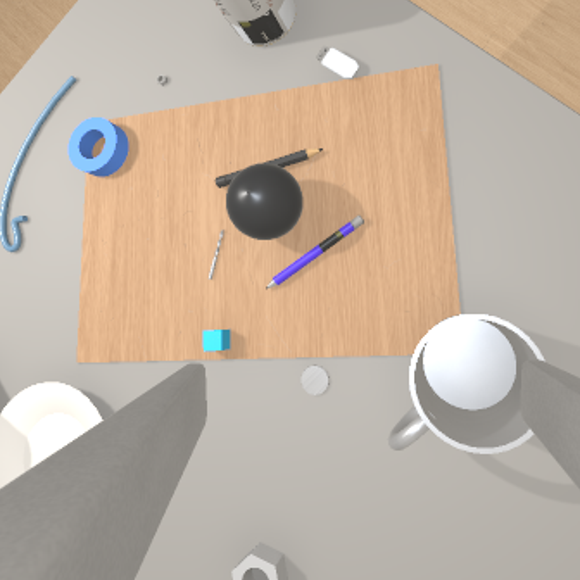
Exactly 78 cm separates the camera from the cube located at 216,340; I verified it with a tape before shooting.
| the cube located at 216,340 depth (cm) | 78 |
